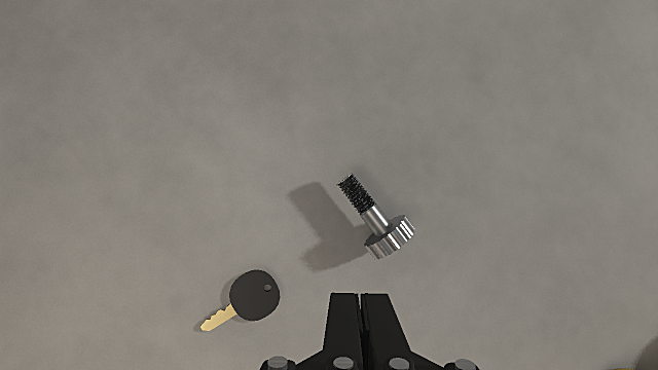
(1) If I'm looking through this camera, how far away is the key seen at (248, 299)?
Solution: 9.8 inches
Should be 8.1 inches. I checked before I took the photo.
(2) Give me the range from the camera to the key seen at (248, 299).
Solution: 8.1 inches
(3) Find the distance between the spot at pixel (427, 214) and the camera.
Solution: 8.8 inches
